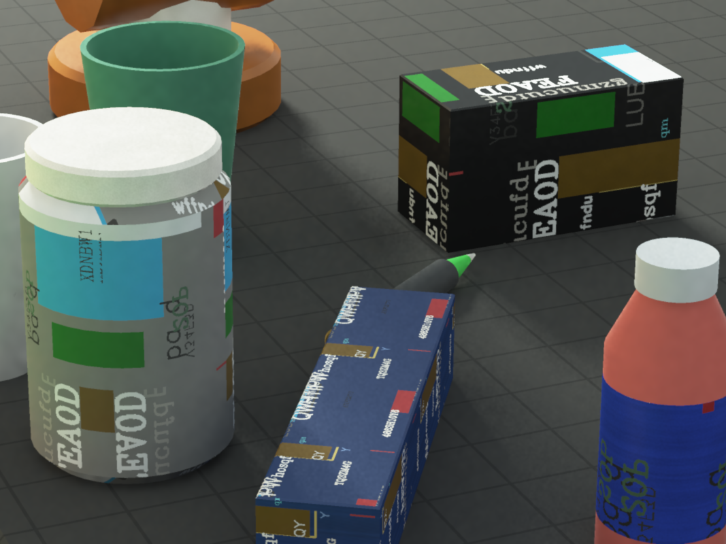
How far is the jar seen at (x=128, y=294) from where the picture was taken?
36.8 in
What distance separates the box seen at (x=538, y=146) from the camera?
47 in
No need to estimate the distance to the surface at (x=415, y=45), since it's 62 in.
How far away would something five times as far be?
310 in
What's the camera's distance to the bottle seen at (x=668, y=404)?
36.3 in
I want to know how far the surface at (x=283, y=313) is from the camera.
46.6 in
